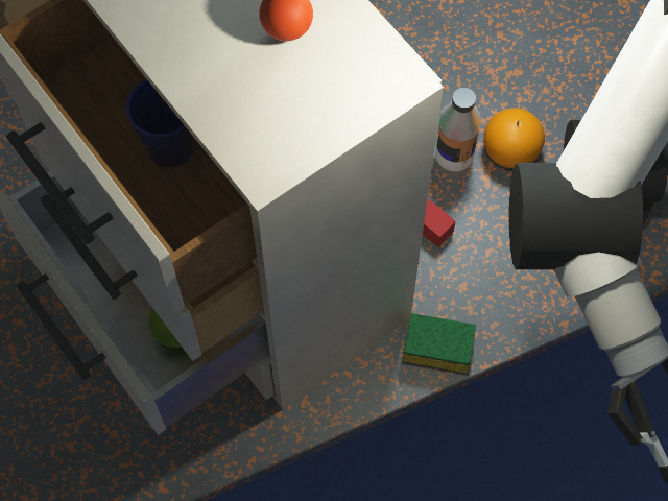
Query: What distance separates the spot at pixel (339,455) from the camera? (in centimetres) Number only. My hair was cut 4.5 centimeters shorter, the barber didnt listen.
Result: 235.1
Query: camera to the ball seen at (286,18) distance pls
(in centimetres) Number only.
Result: 120
